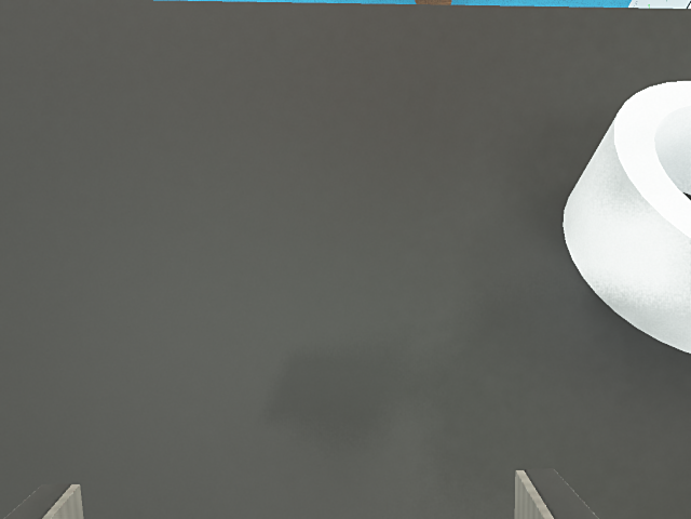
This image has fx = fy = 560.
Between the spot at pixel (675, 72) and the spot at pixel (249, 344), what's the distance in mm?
295 mm
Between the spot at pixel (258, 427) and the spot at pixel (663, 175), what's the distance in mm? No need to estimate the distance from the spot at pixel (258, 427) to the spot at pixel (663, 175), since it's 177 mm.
177 mm
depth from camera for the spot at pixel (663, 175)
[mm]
213 mm
